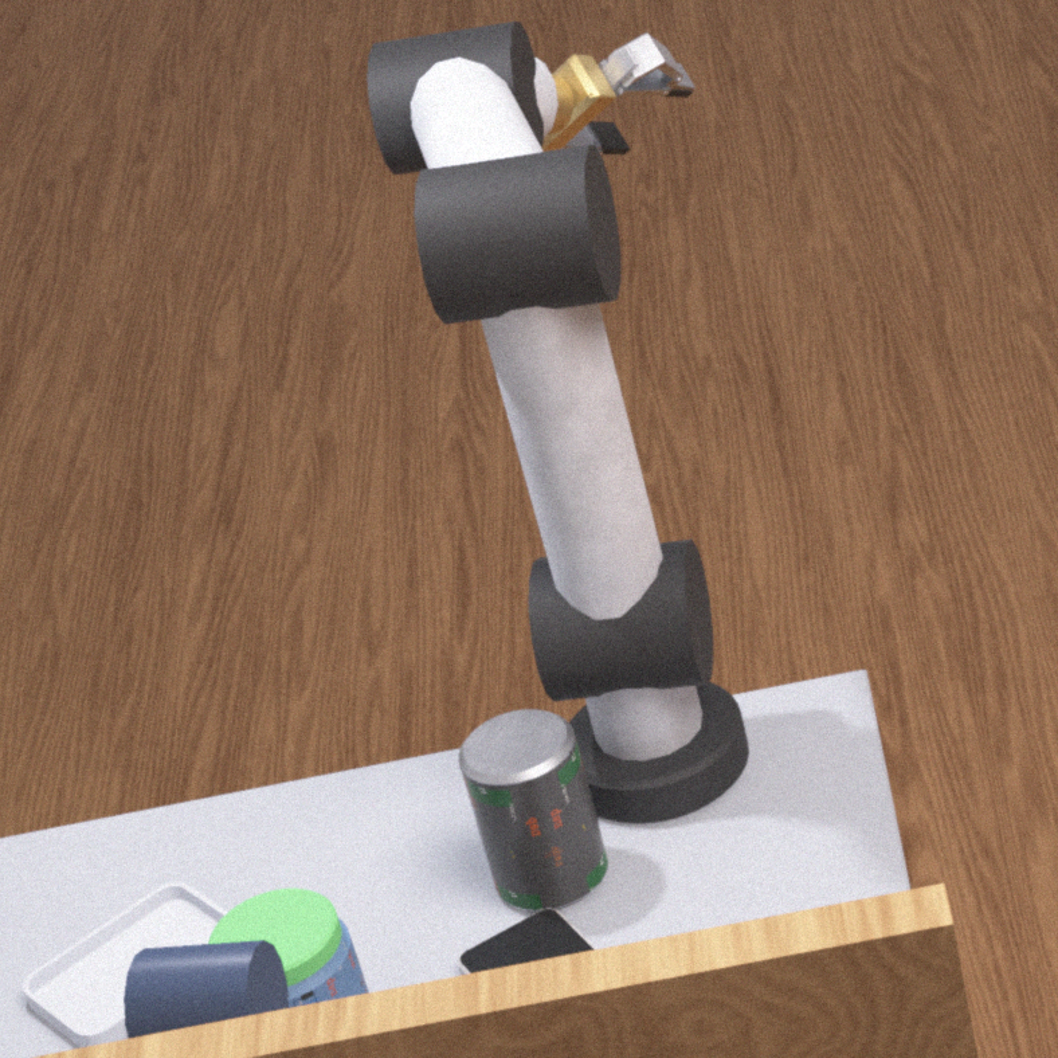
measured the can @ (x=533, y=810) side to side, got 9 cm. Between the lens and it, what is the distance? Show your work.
Real span = 9.0 cm (from the question)
Edge pixels: (476, 826), (590, 794)
Apparent span = √((590 - 476)² + (826 - 794)²) = 118 px
Focal length ≈ 2930 px
Distance from the camera = focal length · real span / apparent span = 2930 · 9.0 / 118 = 223.5 cm
